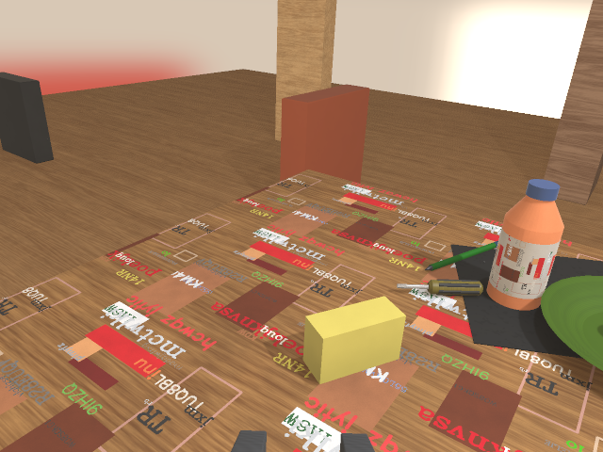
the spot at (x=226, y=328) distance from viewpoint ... 48.5 cm
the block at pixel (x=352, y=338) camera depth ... 41.4 cm
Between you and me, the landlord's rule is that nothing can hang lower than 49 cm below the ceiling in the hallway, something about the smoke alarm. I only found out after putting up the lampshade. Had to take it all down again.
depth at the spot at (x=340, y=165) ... 232.8 cm
